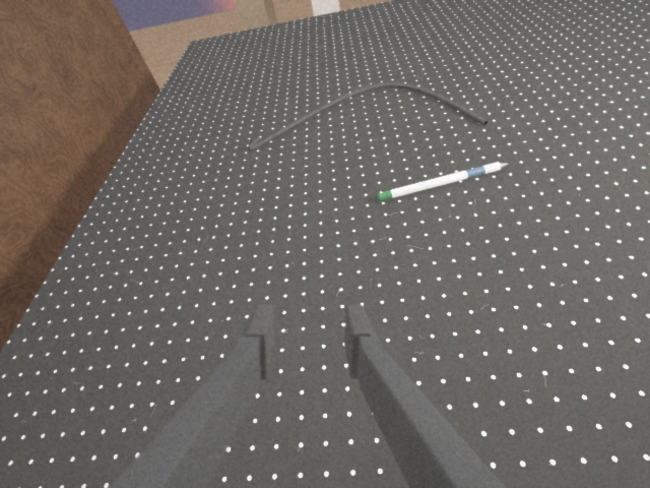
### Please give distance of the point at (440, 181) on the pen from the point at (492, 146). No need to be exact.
Looks like 0.09 m.

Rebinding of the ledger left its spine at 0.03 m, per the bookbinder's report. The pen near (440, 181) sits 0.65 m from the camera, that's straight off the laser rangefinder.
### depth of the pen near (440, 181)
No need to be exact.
It's 0.65 m away.

